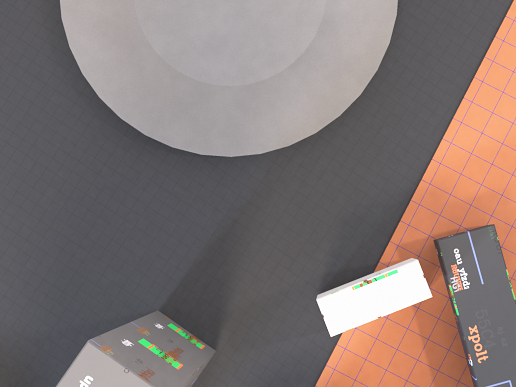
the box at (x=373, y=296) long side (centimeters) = 7.4
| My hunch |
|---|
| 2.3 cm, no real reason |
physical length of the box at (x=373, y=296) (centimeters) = 7.4
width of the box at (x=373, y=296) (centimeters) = 2.9
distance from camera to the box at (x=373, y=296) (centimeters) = 94.1
